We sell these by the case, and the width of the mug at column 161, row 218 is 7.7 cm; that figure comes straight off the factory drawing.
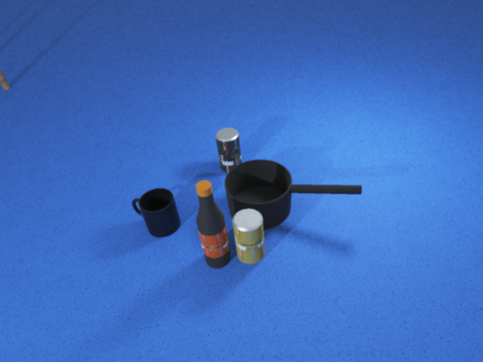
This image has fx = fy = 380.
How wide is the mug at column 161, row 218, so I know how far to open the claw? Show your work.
Physical size = 7.7 cm (from the question)
Answer: 7.7 cm
